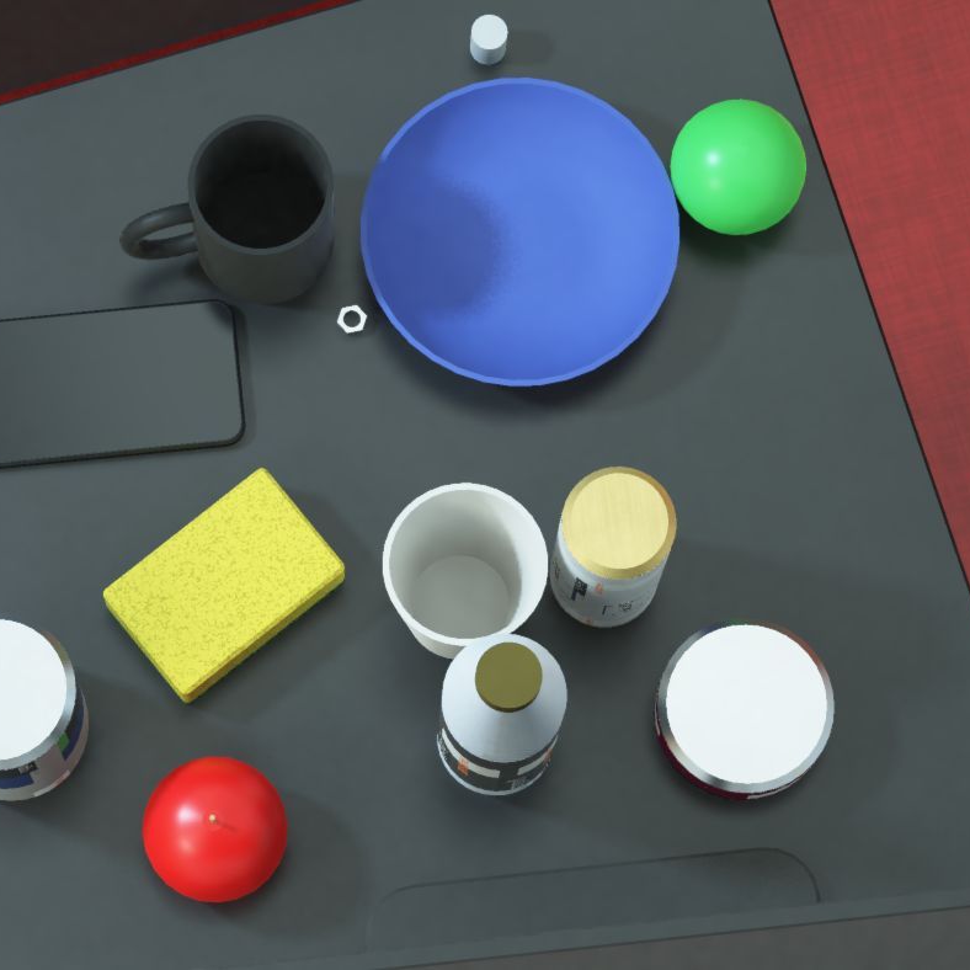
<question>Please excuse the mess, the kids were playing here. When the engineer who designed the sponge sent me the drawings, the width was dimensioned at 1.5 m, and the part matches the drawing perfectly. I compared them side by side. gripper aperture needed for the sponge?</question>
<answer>It looks closer to 0.07 m, so I'd double-check that 1.5 m.</answer>
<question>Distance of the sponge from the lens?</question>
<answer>2.11 m</answer>
